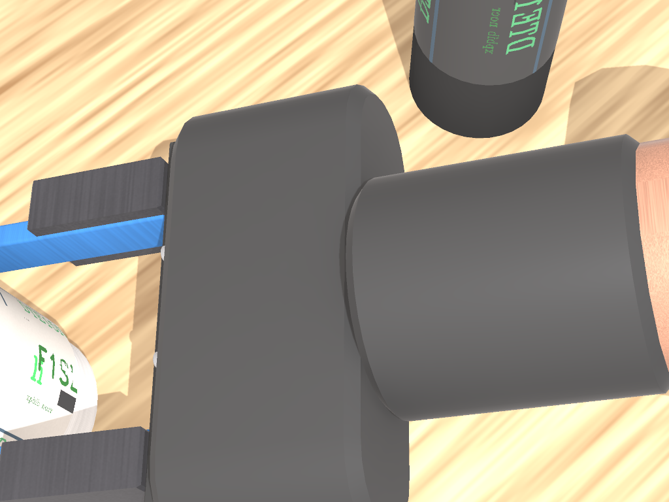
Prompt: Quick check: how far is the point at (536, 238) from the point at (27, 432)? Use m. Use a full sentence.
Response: In the real scene, the point at (536, 238) and the point at (27, 432) are separated by 0.194 m, point to point.

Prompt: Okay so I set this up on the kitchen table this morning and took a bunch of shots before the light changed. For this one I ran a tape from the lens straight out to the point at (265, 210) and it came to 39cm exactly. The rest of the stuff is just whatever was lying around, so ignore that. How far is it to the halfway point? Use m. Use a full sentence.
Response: Going by the figure you gave, it's 0.195 m.

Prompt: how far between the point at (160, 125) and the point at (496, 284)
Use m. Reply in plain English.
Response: Straight-line distance, the point at (160, 125) to the point at (496, 284): 0.274 m.

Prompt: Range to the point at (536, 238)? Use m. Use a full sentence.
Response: The point at (536, 238) sits 0.342 m from the camera.

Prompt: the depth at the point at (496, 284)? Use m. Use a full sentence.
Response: The scene depth at the point at (496, 284) is 0.344 m.

